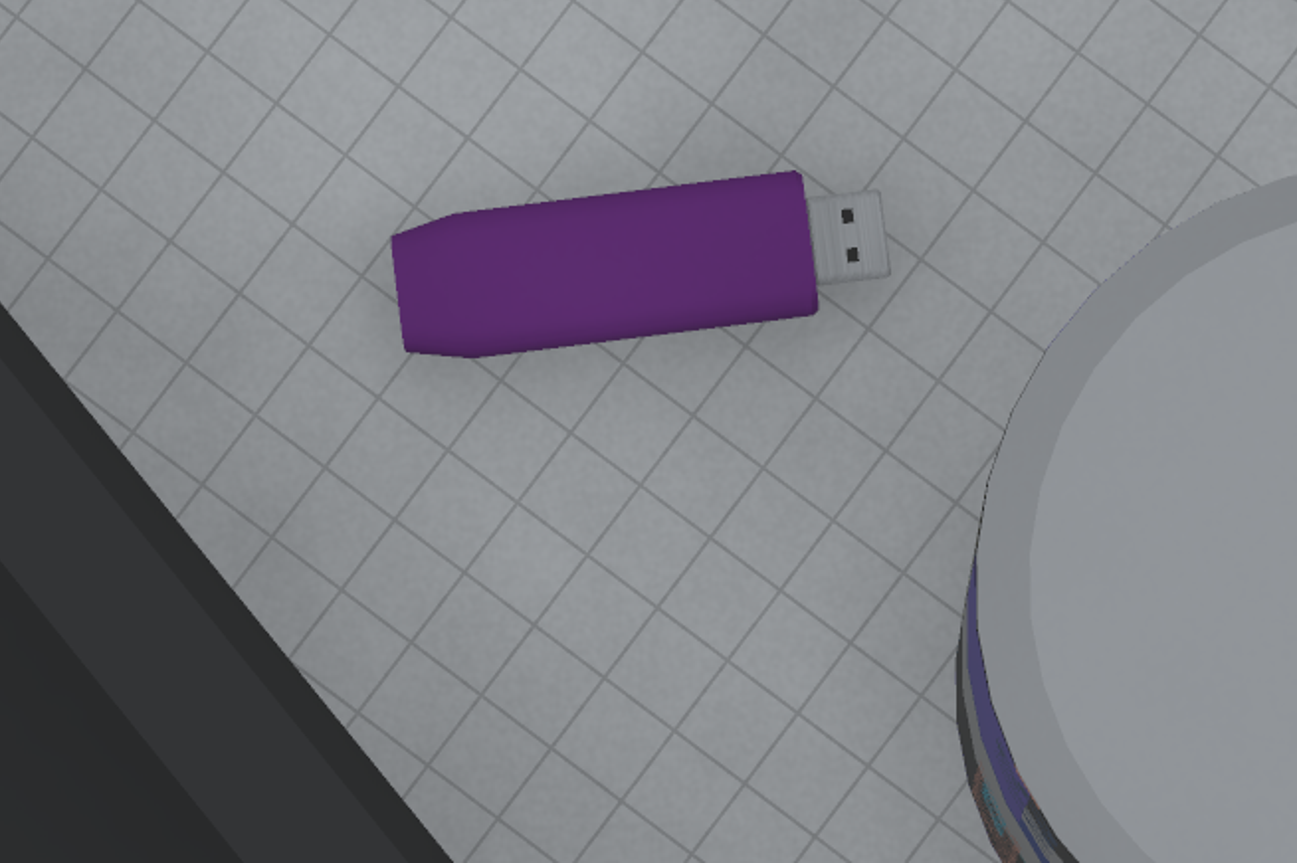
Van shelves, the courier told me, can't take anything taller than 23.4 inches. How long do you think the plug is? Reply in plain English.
The longest visible dimension of the plug is 1.8 inches.
